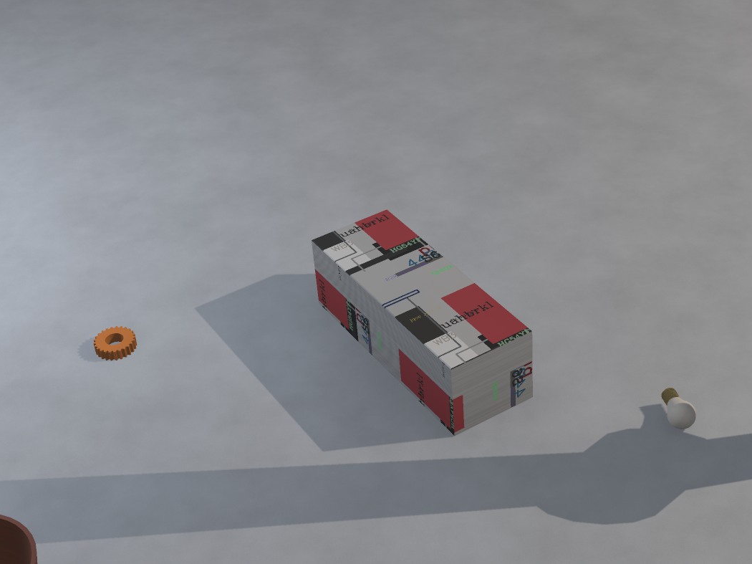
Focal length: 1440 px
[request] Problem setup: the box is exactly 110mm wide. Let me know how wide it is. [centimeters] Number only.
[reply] 11
